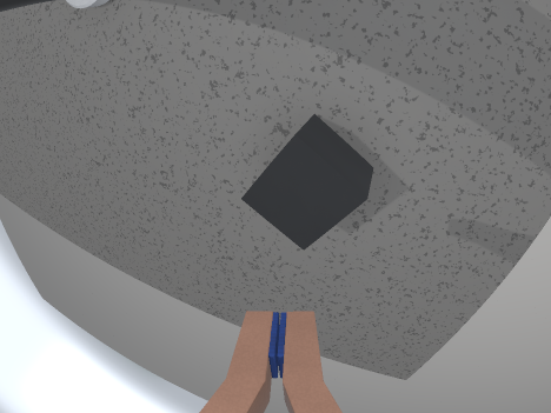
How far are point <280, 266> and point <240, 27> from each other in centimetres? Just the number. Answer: 22.1
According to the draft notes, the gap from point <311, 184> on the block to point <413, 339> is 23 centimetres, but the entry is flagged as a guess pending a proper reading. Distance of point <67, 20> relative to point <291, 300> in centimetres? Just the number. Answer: 39.5
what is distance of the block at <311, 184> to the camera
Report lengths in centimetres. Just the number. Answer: 19.1
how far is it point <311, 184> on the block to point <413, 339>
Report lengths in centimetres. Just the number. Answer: 23.9
